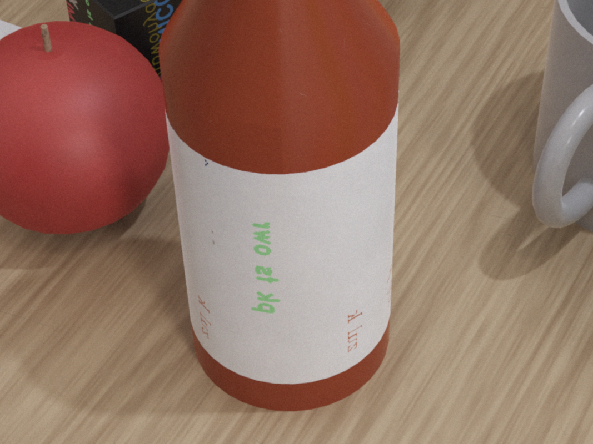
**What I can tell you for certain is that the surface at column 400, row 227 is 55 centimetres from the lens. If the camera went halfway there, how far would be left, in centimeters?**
27.5 centimetres

